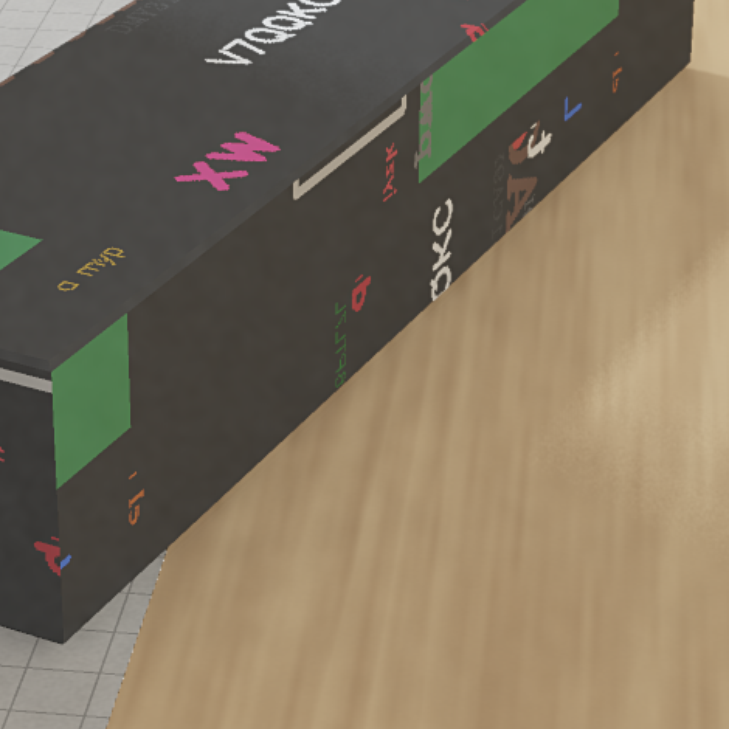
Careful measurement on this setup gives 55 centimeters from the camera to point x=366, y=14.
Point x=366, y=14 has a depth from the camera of 55 centimeters.
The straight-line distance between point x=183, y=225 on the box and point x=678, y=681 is 10.7 centimeters.
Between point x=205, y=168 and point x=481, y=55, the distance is 8.1 centimeters.
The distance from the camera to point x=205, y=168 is 48.6 centimeters.
